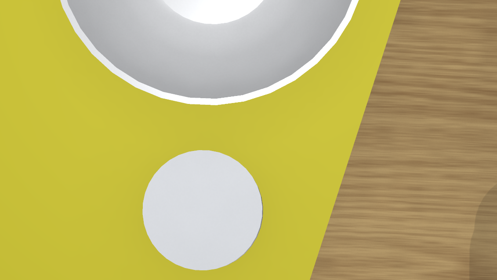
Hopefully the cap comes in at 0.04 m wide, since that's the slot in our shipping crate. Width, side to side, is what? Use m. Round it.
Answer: 0.06 m.
